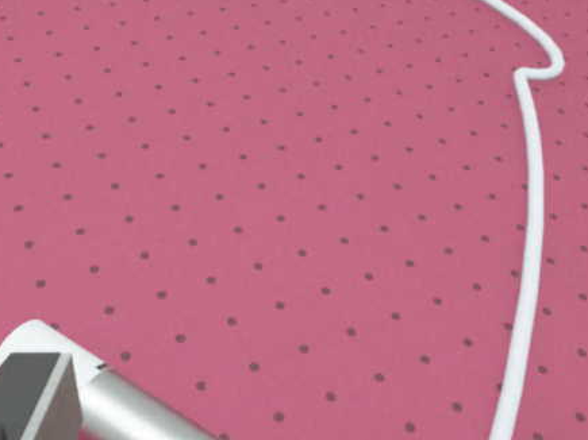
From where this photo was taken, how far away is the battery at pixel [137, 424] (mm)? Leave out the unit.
150

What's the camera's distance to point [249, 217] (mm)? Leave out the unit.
221

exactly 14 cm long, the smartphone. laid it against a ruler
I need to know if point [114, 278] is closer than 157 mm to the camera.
no

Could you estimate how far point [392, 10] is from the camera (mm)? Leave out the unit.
325

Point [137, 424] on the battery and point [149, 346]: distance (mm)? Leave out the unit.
36

